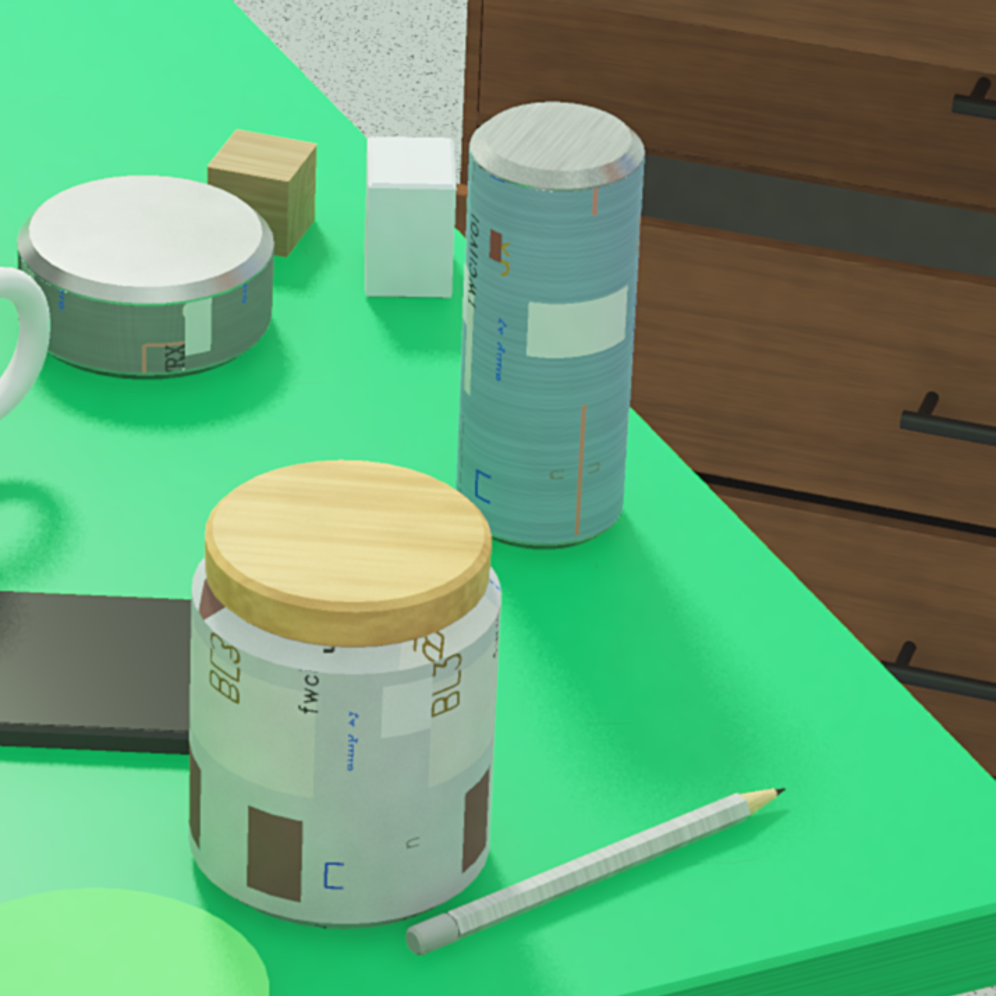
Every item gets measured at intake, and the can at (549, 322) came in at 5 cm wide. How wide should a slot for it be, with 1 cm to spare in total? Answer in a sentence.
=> It works out to 6 cm.
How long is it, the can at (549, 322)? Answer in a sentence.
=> The overall length of the can at (549, 322) works out to 13 cm.
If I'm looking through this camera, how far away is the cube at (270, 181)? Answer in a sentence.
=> The depth of the cube at (270, 181) is 192 cm.
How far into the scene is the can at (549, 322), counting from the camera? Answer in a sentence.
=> Measured from the camera, the can at (549, 322) is 173 cm away.
